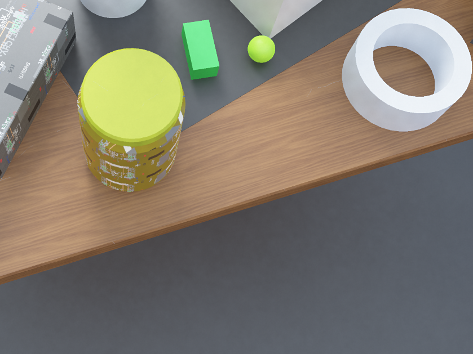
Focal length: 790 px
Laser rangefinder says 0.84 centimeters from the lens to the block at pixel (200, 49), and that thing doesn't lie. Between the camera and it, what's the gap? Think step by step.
0.84 centimeters can't be right, so I'll go by the picture.
Actual size ≈ 2.9 cm
Endpoints: (185, 52), (214, 46)
Size in pixels = √((214 − 185)² + (52 − 46)²) = 30 px
Distance = focal length × actual size ÷ size in pixels = 790 × 2.9 ÷ 30 = 76.4 cm
